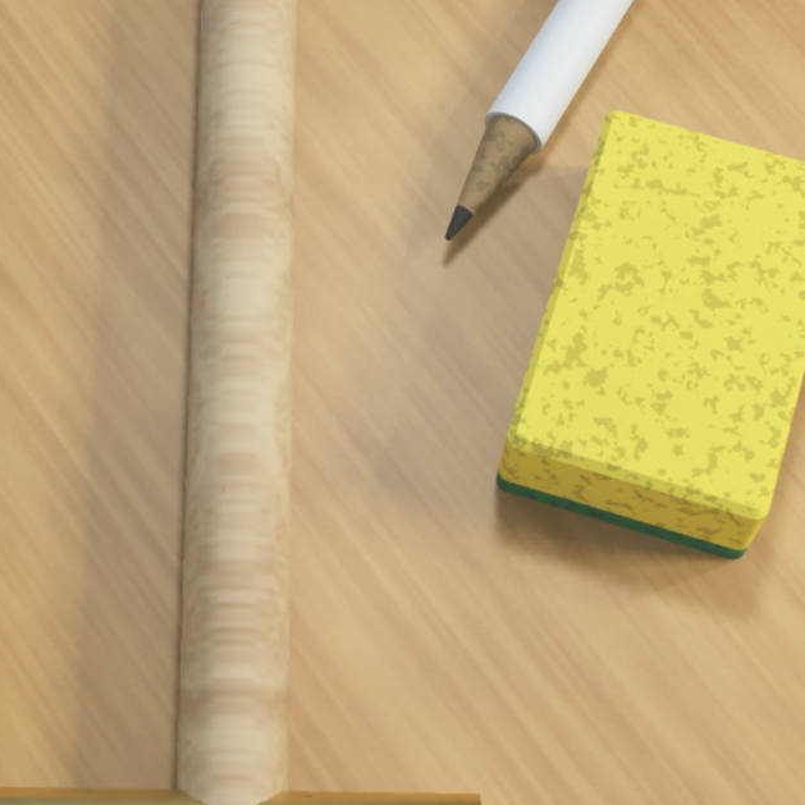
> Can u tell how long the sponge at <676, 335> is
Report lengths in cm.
9.9
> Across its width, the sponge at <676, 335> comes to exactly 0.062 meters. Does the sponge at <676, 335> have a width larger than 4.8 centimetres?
Yes.
